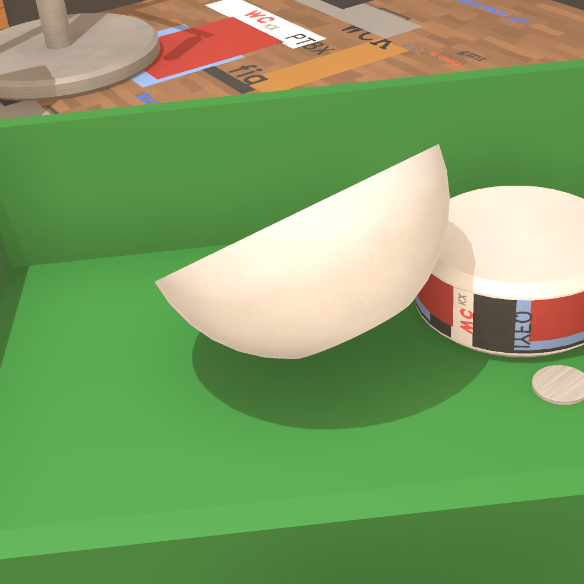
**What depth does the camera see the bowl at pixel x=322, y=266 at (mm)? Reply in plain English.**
Depth: 320 mm.

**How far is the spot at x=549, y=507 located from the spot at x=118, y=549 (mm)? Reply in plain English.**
Close to 101 mm.

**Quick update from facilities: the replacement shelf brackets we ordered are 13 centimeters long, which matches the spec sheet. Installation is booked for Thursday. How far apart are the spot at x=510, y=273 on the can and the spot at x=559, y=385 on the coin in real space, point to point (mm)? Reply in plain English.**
Around 46 mm, point to point.

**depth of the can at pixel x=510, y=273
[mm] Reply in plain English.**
Close to 374 mm.

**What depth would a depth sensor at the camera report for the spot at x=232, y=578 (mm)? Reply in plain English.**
About 236 mm from the camera.

